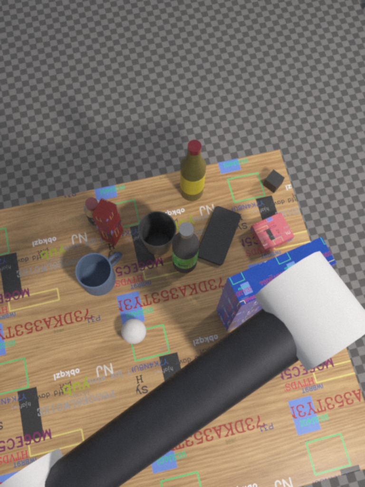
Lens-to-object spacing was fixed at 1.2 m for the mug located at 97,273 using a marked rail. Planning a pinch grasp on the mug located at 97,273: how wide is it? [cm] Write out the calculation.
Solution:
Distance from the camera ≈ 120.0 cm (as stated)
Opposite edges: (76, 275), (114, 273)
Size in pixels = √((114 - 76)² + (275 - 273)²) = 38 px
Focal length ≈ 520 px
Real size = distance from the camera × size in pixels / focal length = 120.0 × 38 / 520 = 8.8 cm
